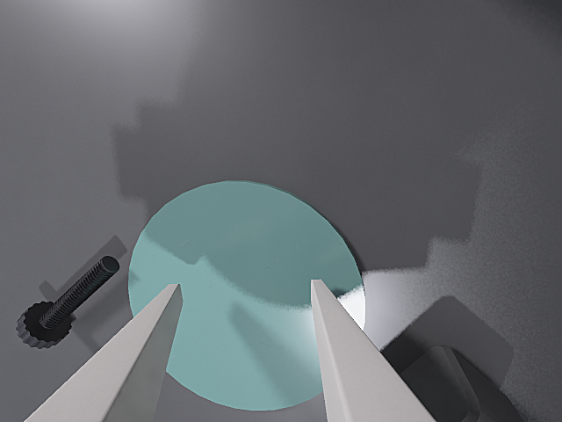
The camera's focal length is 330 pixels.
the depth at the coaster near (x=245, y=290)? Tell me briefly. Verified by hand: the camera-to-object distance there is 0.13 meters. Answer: Based on your figure, 0.13 meters.
